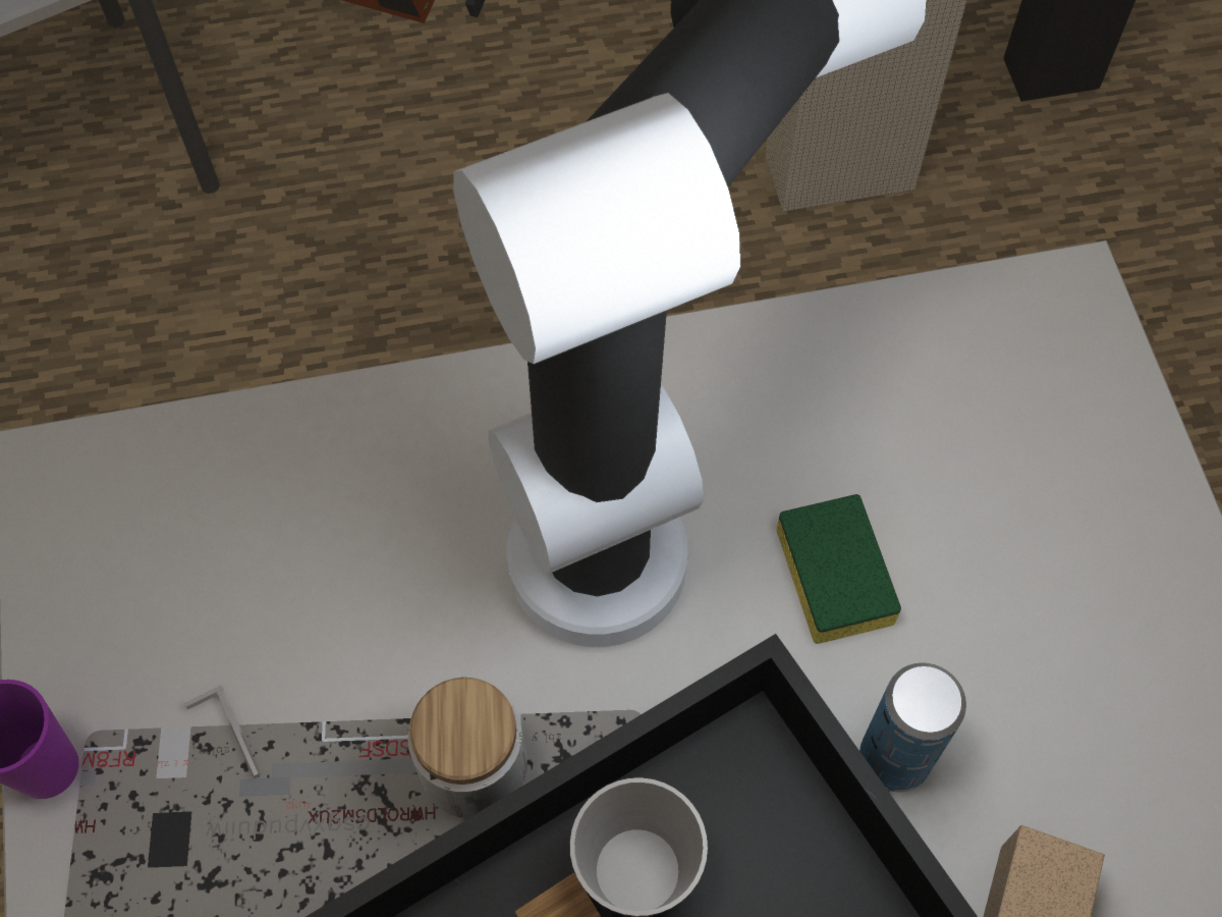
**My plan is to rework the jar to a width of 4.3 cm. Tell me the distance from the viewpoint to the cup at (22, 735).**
112.8 cm

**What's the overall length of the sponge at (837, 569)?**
10.5 cm

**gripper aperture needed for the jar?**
7.6 cm

